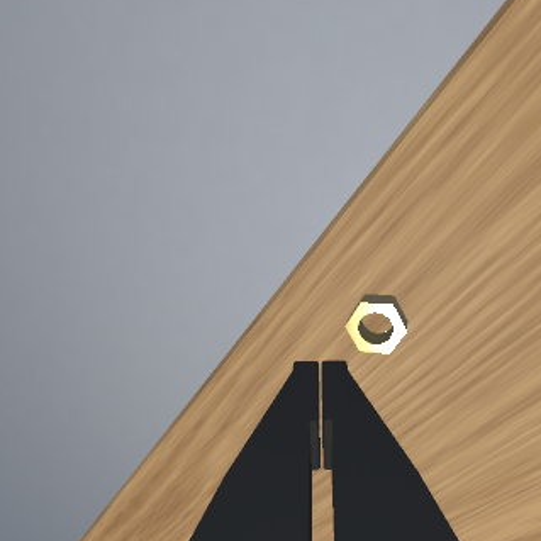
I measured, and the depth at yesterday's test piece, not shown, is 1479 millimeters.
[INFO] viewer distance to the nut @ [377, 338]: 130 millimeters.
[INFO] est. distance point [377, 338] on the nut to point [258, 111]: 931 millimeters.
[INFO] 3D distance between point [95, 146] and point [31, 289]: 604 millimeters.
